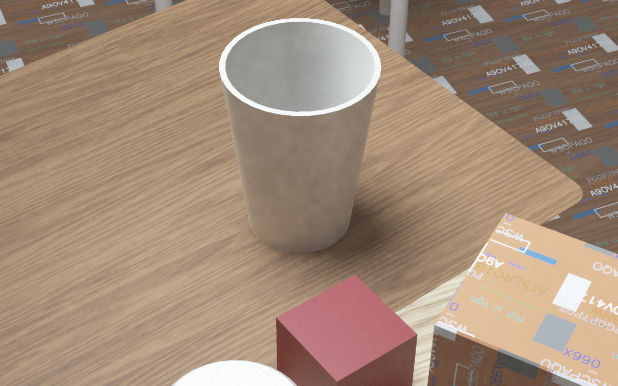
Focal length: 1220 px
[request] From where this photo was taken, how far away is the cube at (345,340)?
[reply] 560 millimeters
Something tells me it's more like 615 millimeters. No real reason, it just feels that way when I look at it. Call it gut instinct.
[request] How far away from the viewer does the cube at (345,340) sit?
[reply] 560 millimeters
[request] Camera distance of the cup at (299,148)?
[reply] 602 millimeters
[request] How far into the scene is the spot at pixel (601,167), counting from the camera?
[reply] 2087 millimeters
